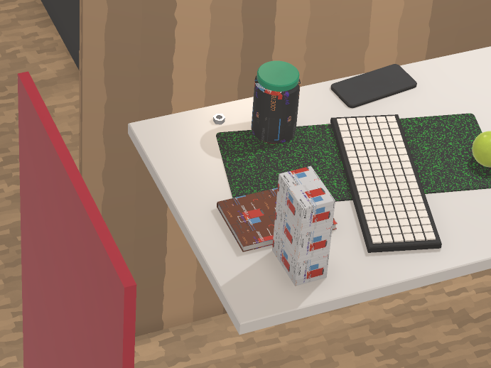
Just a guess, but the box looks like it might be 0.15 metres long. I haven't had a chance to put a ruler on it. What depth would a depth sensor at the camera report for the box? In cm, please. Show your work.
True size ≈ 20.2 cm
Edge pixels: (298, 285), (308, 166)
Apparent size = √((308 - 298)² + (285 - 166)²) = 119 px
Focal length ≈ 1800 px
Distance from the camera = focal length × true size / apparent size = 1800 × 20.2 / 119 = 305.5 cm
